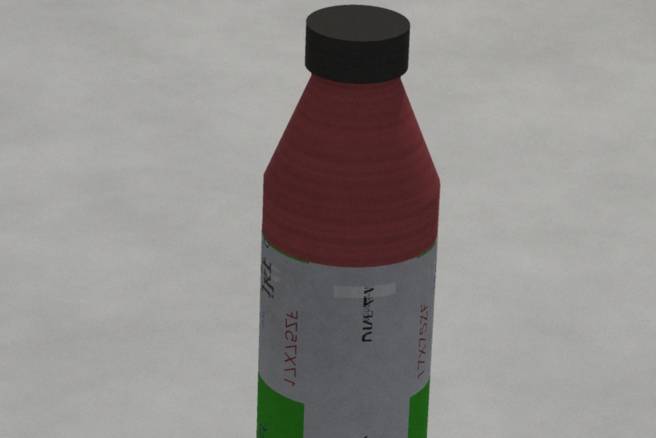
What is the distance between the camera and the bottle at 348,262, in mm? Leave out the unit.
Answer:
801
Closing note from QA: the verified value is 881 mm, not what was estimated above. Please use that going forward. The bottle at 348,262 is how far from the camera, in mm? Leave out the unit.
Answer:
881
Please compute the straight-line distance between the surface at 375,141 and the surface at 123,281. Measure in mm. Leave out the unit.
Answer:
259
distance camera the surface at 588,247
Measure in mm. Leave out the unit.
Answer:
1154
